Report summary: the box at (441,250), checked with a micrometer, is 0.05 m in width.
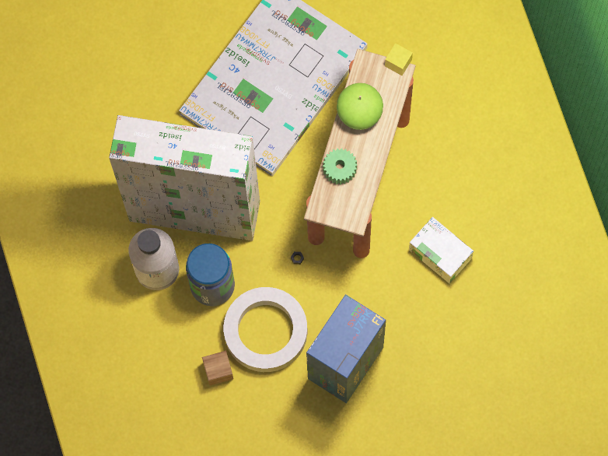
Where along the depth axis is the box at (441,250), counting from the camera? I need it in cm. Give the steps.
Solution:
Physical size = 5.0 cm (as stated)
Opposite edges: (427, 265), (453, 234)
Size in pixels = sqrt((453 - 427)**2 + (265 - 234)**2) = 40 px
Focal length ~ 2190 px
Distance = focal length * physical size / size in pixels = 2190 * 5.0 / 40 = 273.8 cm
